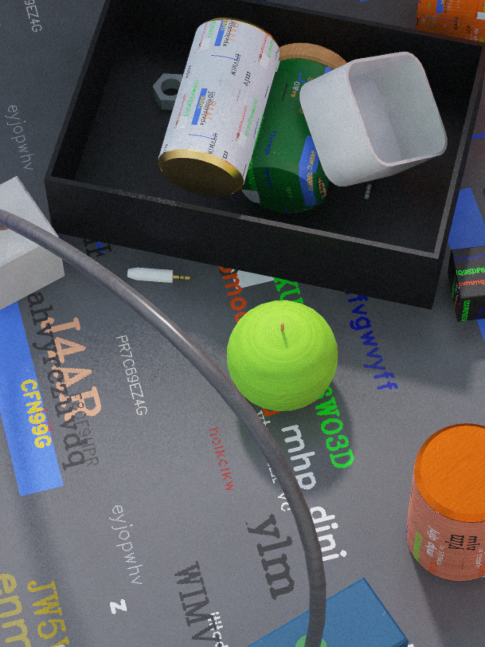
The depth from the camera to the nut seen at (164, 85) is 1.79 meters.
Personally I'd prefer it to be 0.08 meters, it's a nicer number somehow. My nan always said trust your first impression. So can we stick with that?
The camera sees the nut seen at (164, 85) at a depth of 1.79 meters.
